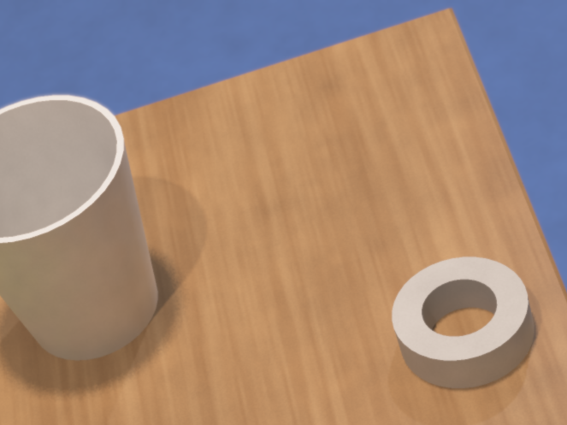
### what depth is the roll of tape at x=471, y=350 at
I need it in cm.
74.1 centimetres

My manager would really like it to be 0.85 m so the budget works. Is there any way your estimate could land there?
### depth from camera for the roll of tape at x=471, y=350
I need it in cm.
74.1 centimetres

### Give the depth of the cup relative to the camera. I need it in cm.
84.1 centimetres

